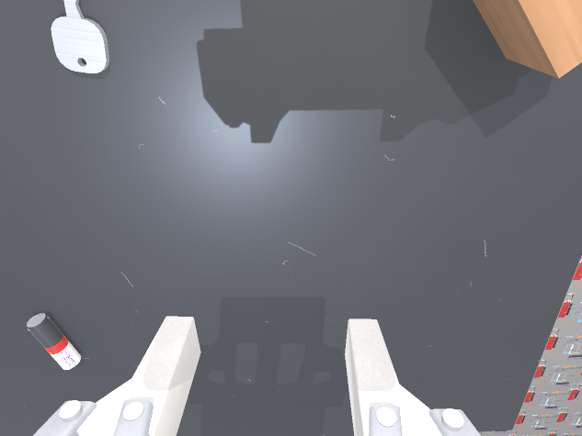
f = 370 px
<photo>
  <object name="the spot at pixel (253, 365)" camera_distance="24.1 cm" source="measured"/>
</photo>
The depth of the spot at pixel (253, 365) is 24.1 cm.
